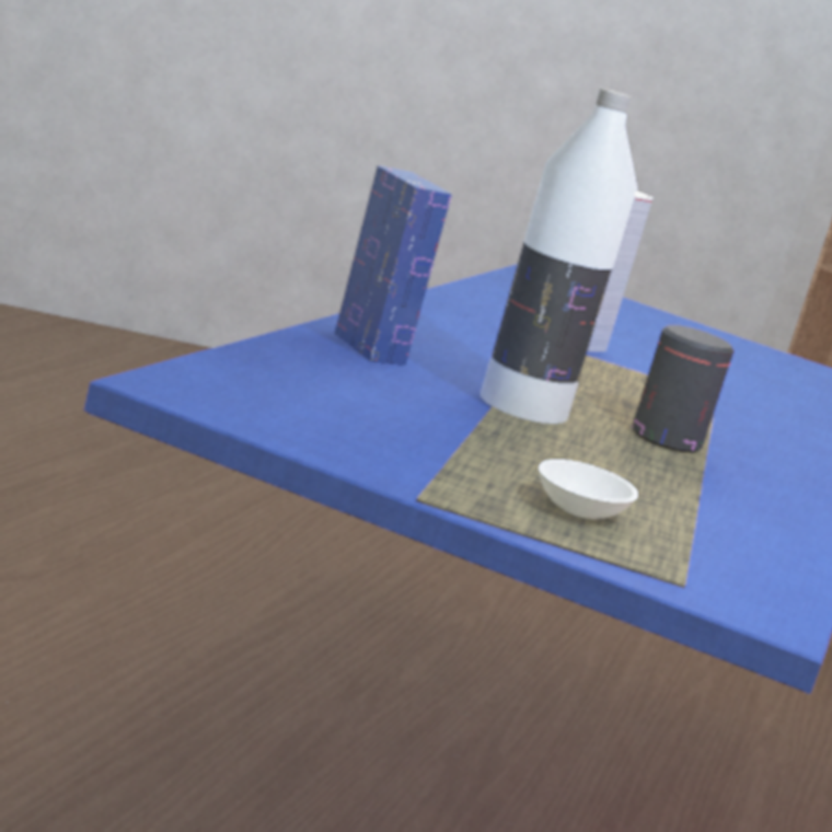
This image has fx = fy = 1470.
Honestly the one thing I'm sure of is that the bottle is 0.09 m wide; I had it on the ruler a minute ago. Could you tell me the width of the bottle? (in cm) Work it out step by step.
Actual size ≈ 9.0 cm, as given
There's nothing to calculate: the width is 9.0 cm.
